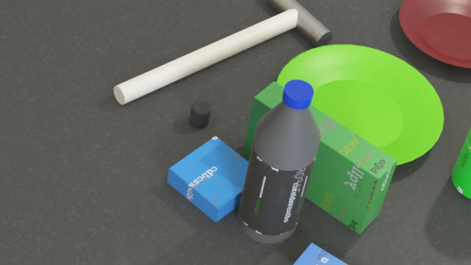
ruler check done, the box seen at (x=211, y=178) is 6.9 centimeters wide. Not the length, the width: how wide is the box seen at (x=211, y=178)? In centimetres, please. 6.9 centimeters
